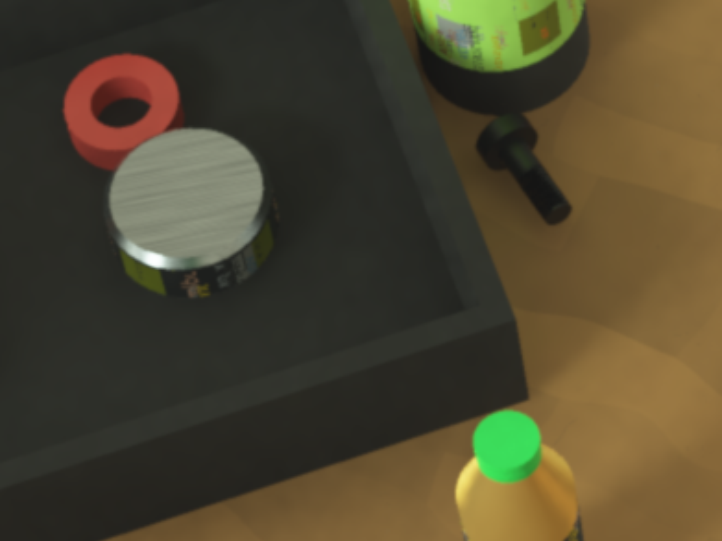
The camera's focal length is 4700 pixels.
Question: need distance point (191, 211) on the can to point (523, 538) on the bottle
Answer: Looks like 30cm.

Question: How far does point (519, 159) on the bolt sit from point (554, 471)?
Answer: I'd say 26cm.

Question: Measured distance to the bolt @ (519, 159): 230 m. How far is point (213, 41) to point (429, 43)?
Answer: My estimate is 13cm.

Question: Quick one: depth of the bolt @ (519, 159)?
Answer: I think there's been a mix-up: it looks like 234cm, not 230 m.

